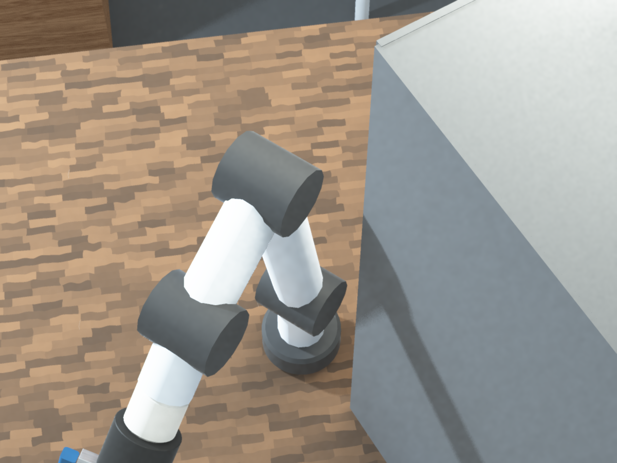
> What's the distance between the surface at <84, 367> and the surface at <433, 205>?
Around 64.7 cm
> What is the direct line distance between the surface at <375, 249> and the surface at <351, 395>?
Around 34.5 cm
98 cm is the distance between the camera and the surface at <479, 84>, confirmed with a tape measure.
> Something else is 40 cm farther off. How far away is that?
138 cm
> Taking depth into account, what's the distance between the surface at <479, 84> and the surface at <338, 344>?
Around 62.5 cm
